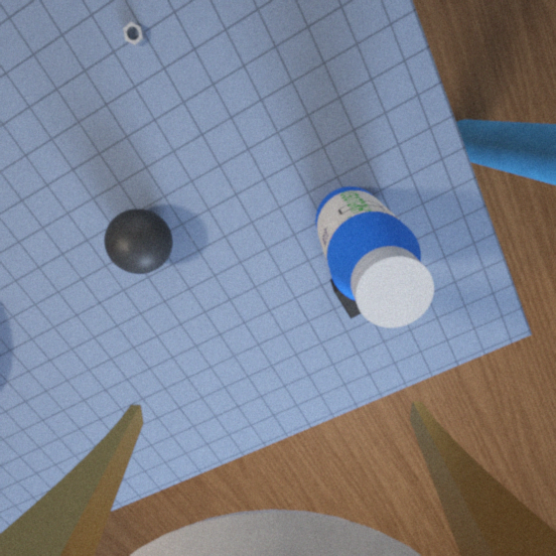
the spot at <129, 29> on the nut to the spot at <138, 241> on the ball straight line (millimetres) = 116
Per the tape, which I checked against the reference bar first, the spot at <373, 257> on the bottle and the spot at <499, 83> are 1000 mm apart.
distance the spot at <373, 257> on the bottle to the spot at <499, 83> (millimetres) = 1000
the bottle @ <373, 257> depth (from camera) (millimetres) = 157
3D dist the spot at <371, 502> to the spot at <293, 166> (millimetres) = 1446
